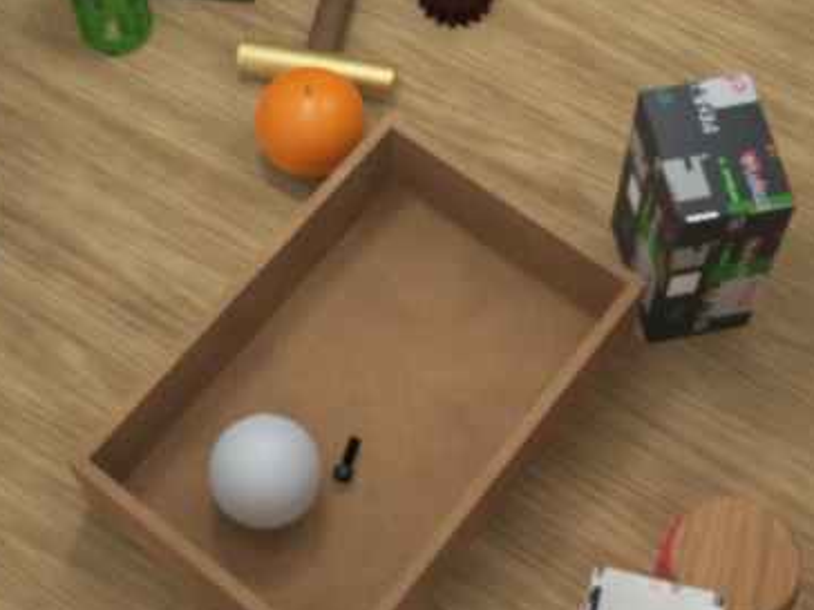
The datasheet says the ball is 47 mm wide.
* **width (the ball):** 47 mm
